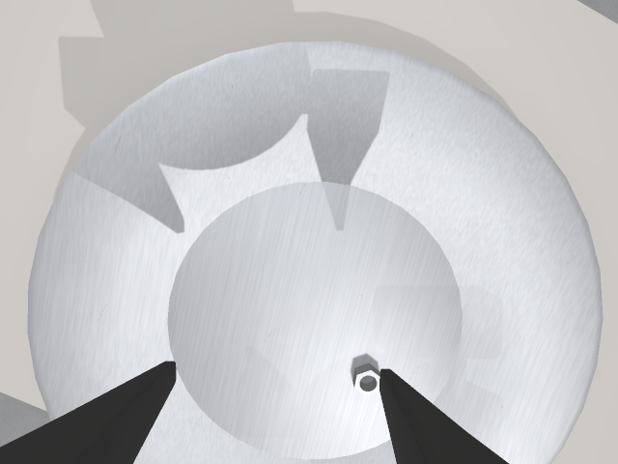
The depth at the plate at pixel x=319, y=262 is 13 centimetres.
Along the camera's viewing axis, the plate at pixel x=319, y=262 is 13 centimetres out.
